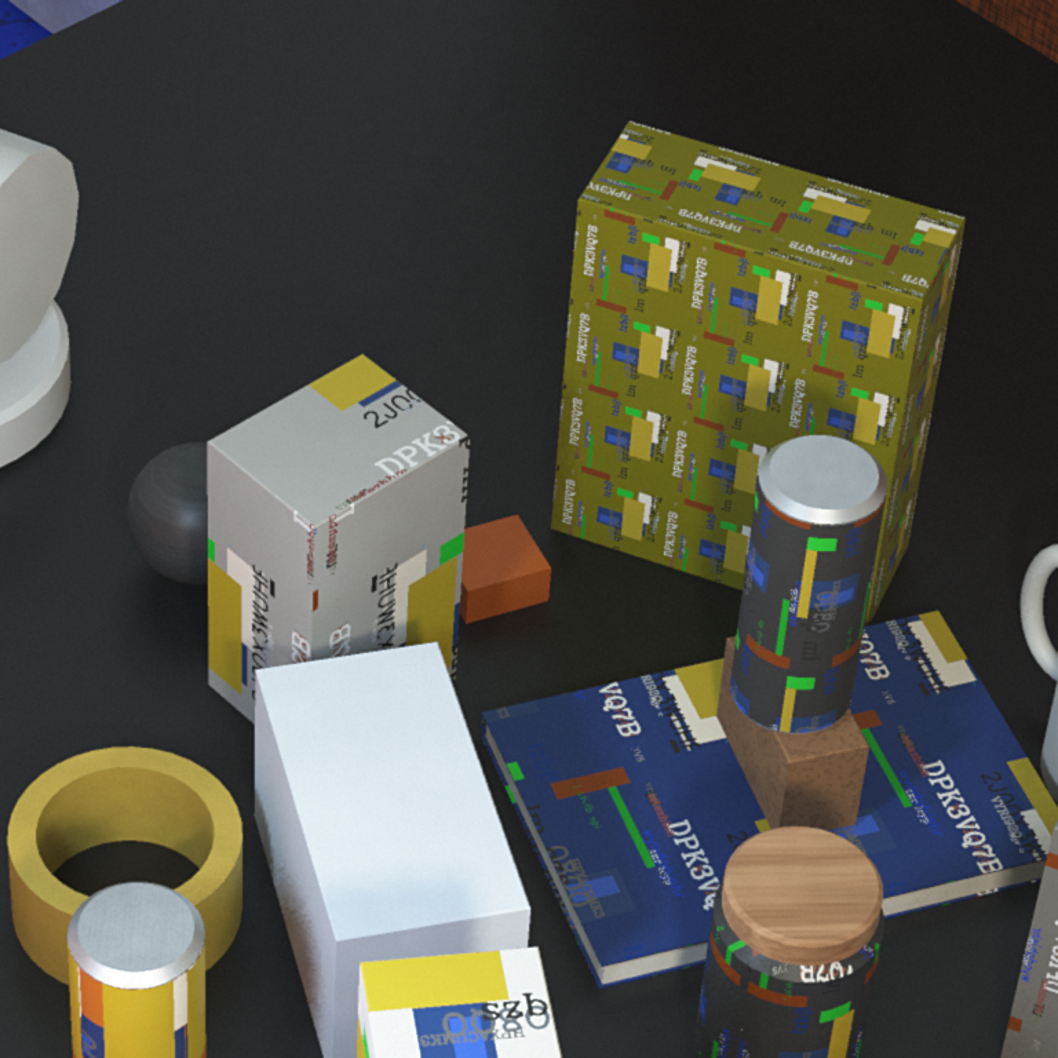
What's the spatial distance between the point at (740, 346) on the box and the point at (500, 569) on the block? 0.16 m
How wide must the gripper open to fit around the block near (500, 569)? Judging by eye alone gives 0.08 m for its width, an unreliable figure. 0.04 m
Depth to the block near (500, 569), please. 1.75 m
